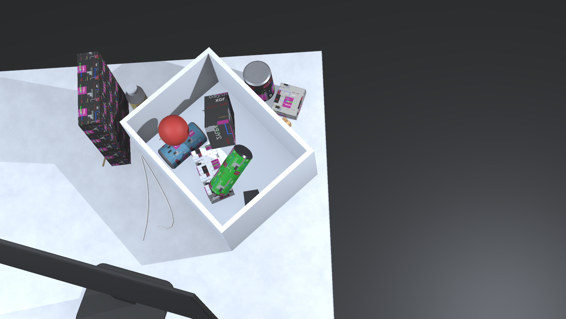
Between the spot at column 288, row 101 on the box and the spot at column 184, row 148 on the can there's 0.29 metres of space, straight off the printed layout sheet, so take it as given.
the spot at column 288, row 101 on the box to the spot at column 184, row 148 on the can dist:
0.29 metres
